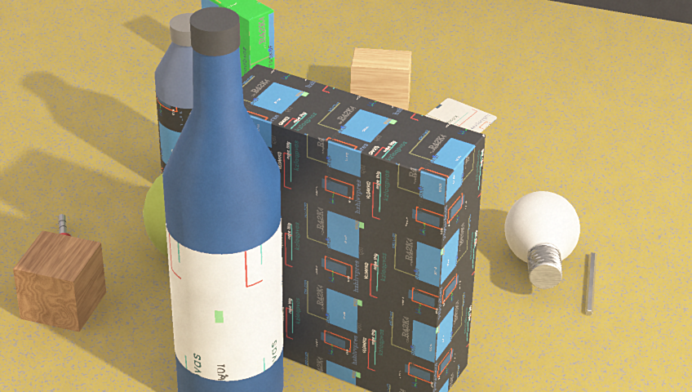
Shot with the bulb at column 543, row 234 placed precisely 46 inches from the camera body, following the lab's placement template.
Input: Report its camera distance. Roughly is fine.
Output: 46 inches
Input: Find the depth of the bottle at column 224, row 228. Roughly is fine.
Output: 38 inches
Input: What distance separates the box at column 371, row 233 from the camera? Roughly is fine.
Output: 40 inches
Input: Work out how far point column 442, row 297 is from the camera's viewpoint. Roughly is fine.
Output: 40 inches
